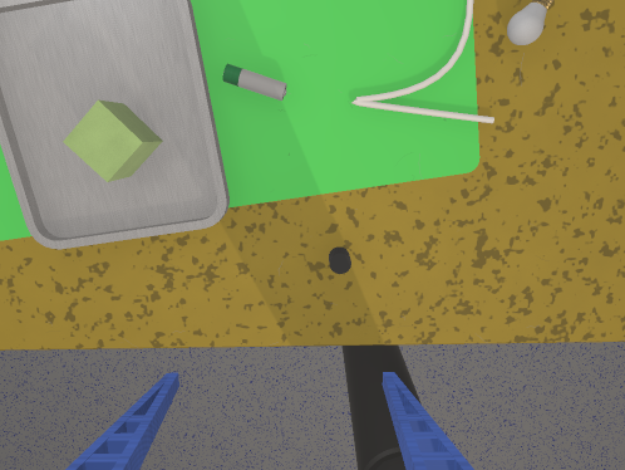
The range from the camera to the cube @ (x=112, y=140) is 31 centimetres.
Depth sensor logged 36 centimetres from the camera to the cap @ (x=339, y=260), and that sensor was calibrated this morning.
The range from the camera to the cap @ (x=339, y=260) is 36 centimetres.
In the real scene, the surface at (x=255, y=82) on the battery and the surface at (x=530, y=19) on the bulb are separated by 21 centimetres, point to point.
